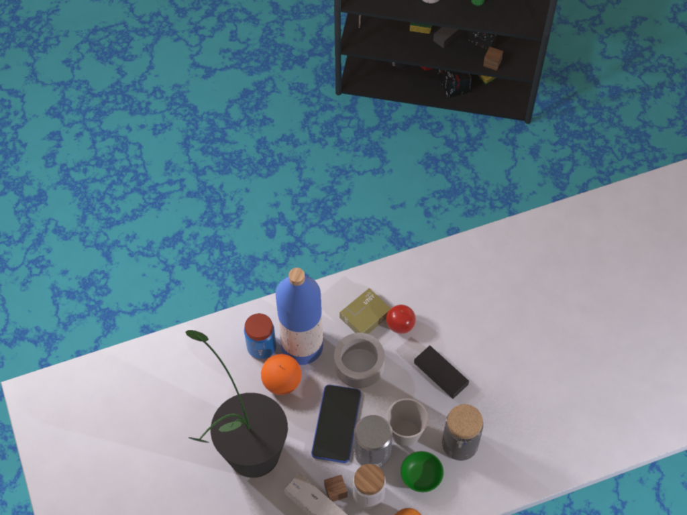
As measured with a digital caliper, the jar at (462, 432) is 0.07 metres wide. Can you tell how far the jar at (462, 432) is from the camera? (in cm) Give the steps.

True size = 7.0 cm (from the question)
Endpoints: (444, 427), (481, 436)
Apparent size = sqrt((481 - 444)**2 + (436 - 427)**2) = 38 px
Focal length ~ 1220 px
Depth = focal length * true size / apparent size = 1220 * 7.0 / 38 = 224.7 cm
